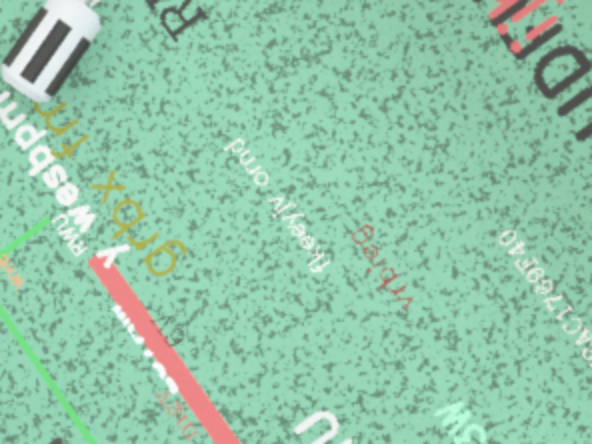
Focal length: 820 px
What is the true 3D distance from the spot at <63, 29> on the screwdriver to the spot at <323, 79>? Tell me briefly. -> They're about 99 millimetres apart.
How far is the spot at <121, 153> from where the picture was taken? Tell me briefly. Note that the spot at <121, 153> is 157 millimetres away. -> 157 millimetres from the camera.
